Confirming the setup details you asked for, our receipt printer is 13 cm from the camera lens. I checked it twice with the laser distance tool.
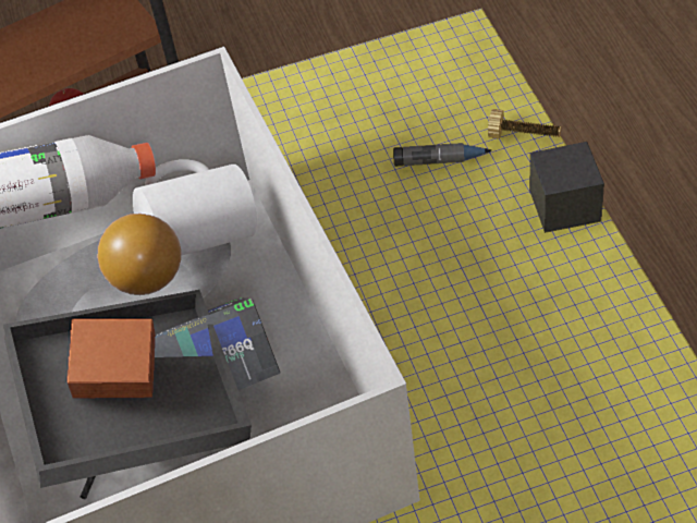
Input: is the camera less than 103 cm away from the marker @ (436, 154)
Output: No
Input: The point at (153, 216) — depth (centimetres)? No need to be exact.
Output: Around 108 cm
